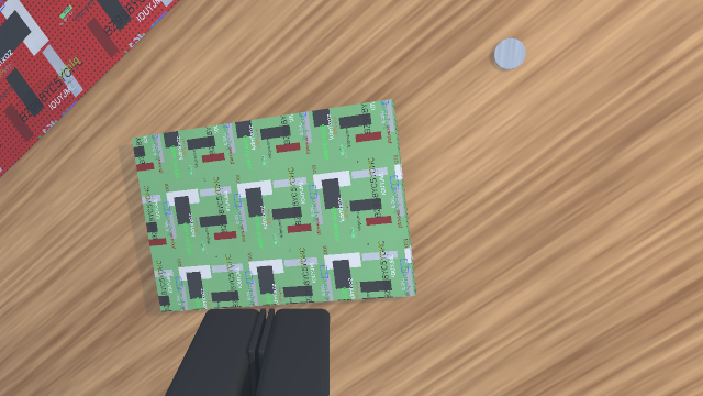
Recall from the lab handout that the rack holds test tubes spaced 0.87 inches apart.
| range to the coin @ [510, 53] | 12.5 inches |
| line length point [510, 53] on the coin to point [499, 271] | 5.7 inches |
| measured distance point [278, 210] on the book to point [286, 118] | 2.6 inches |
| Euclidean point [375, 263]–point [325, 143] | 3.5 inches |
